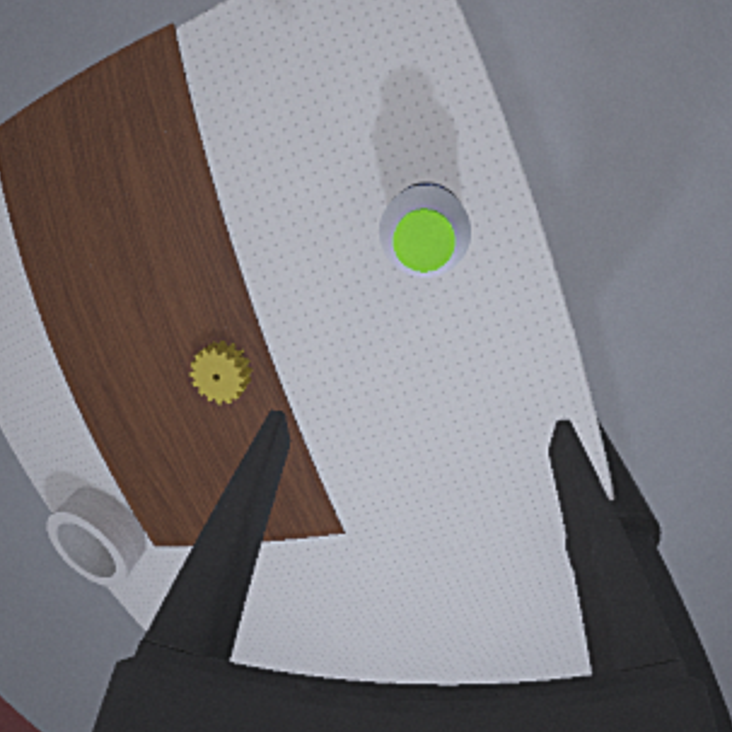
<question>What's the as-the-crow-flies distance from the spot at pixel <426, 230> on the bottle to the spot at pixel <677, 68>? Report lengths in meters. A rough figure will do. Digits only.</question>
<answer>1.06</answer>
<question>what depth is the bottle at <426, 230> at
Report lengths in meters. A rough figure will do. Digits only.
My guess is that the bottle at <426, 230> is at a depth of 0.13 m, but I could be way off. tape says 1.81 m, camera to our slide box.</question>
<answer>0.23</answer>
